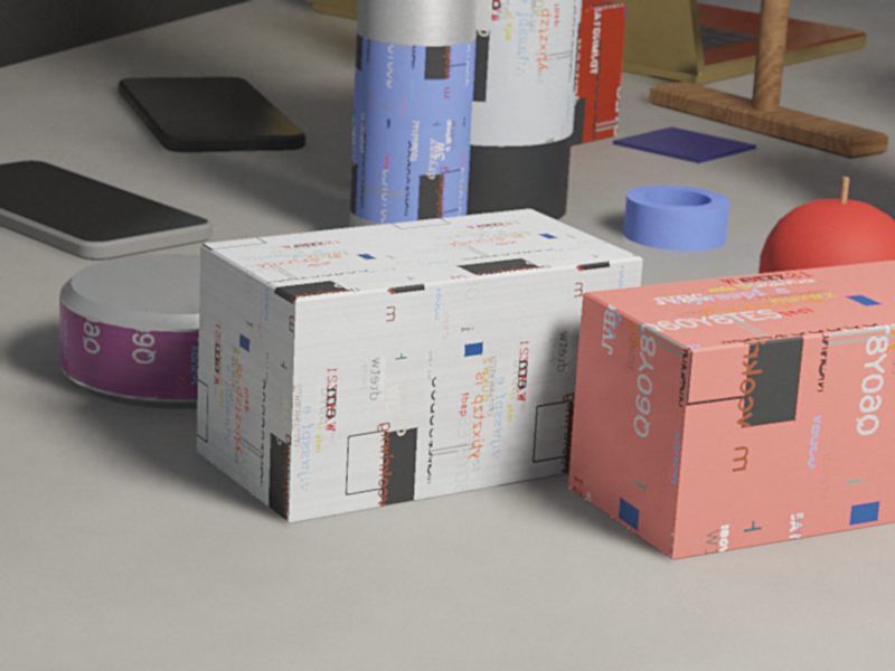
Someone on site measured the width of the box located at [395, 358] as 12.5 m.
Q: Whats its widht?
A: 12.5 m can't be right. It looks like about 12.5 cm.
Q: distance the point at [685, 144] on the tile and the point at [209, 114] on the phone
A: Approx. 26.2 cm
